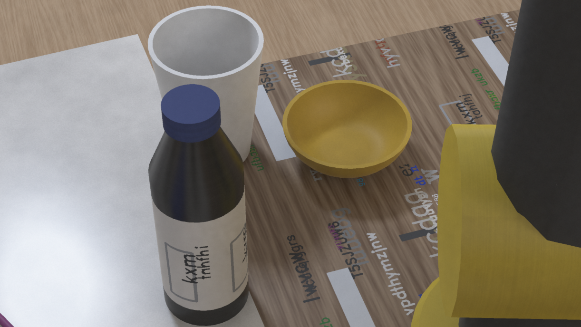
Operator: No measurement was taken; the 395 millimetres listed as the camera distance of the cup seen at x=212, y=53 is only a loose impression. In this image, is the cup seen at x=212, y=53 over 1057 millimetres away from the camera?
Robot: no
